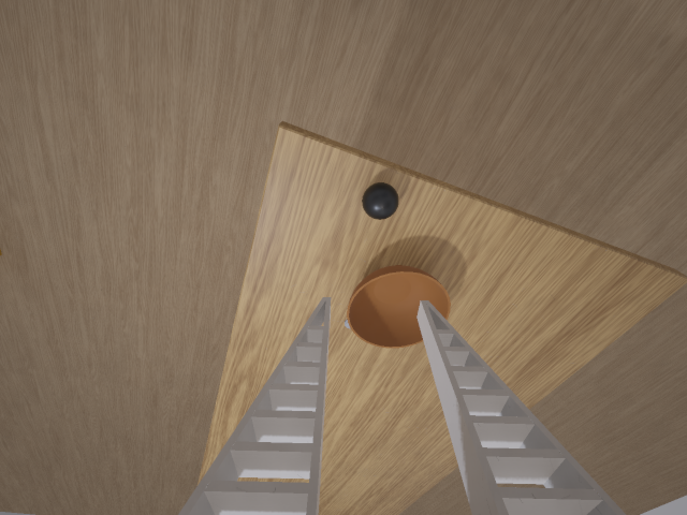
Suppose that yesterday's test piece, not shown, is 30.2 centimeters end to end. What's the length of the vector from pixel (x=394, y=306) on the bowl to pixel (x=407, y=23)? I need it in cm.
Roughly 94.2 cm
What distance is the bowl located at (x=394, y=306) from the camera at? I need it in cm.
Roughly 45.5 cm
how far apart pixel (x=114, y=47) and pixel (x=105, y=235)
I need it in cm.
Roughly 75.1 cm
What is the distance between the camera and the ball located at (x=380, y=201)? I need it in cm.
Roughly 32.2 cm
